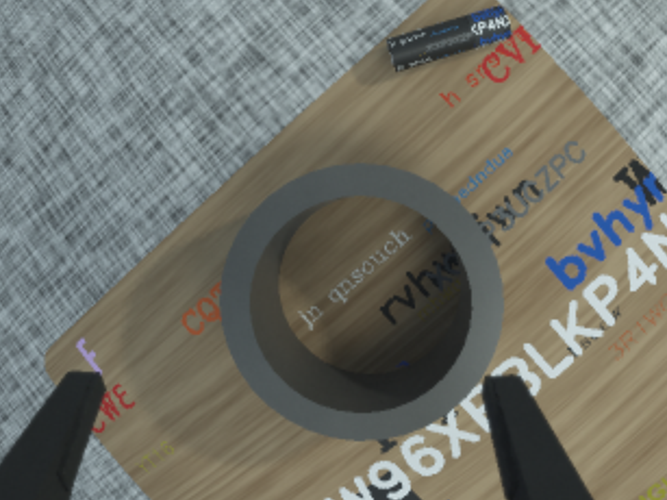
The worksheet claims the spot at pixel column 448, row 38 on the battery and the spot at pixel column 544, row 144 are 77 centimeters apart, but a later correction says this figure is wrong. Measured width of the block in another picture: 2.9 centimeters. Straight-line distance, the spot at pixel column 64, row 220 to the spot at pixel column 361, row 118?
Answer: roughly 14.7 centimeters
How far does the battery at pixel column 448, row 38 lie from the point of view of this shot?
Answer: roughly 22.9 centimeters
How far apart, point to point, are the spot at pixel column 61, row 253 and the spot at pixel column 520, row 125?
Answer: roughly 21.6 centimeters
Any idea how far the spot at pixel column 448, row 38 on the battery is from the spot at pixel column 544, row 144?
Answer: roughly 6 centimeters
